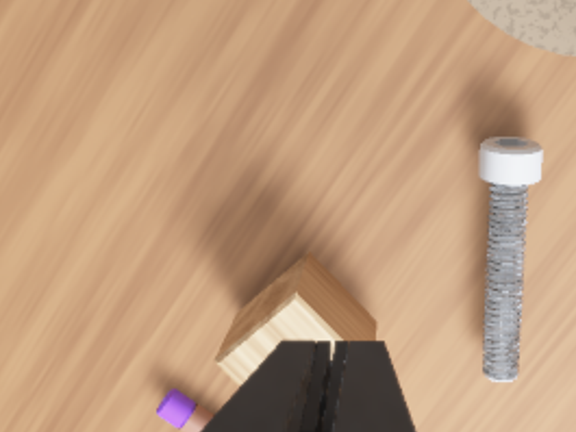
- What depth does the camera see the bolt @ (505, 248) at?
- 23.2 centimeters
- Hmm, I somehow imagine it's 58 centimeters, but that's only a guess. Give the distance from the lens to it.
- 23.2 centimeters
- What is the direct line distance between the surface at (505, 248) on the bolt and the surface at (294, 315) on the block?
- 6.6 centimeters
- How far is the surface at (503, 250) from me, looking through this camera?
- 23.2 centimeters
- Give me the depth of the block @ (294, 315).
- 22.9 centimeters
